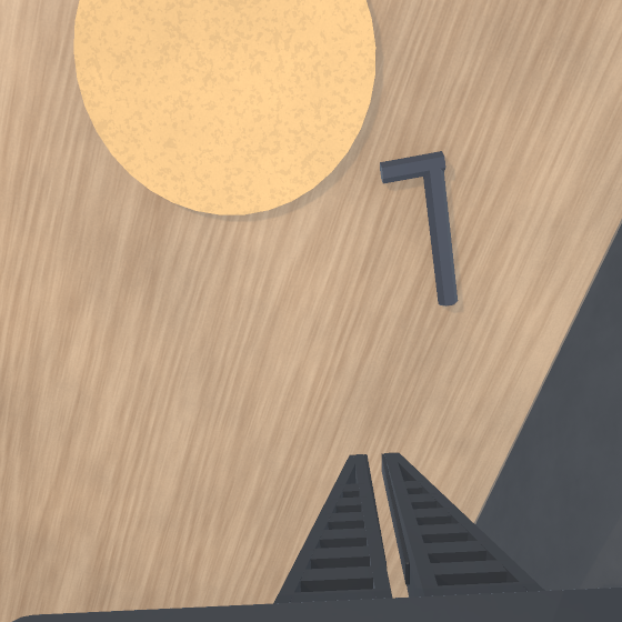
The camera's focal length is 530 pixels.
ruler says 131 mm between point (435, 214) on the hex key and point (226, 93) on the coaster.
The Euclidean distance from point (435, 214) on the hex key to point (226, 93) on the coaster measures 131 mm.
